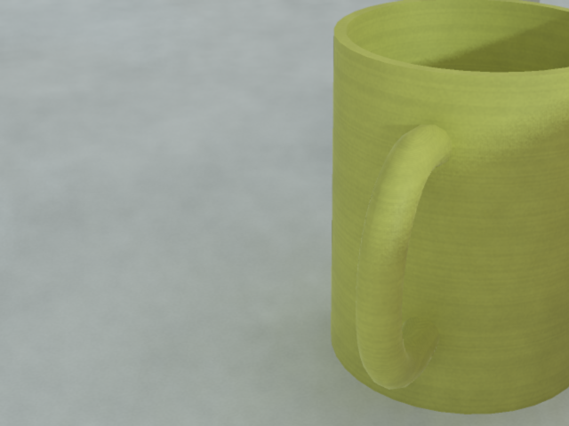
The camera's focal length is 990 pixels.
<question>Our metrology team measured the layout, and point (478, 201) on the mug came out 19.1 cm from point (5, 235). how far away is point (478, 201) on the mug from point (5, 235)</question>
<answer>19.1 cm</answer>
